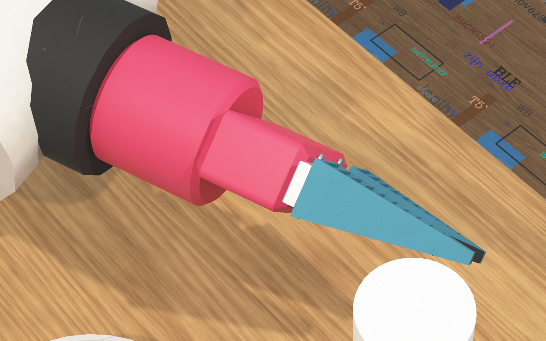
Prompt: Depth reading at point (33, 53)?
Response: Roughly 559 mm.

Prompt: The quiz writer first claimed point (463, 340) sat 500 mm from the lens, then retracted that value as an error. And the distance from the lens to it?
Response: Roughly 313 mm.

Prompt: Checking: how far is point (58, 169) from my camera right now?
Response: Somewhere near 726 mm.

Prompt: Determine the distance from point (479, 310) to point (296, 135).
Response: The distance is about 158 mm.

